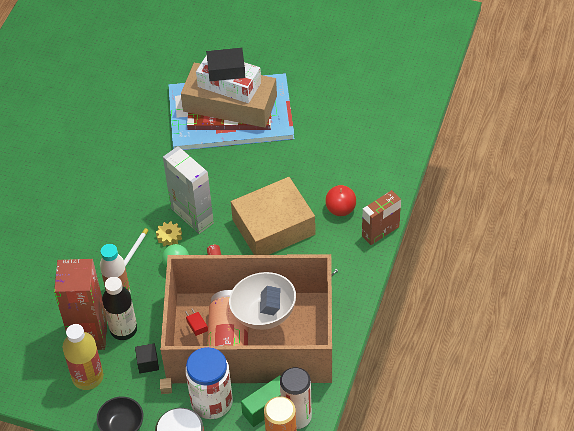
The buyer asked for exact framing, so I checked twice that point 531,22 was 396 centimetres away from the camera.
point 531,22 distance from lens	396 centimetres
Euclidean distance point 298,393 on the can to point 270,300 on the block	21 centimetres
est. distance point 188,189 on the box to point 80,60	55 centimetres
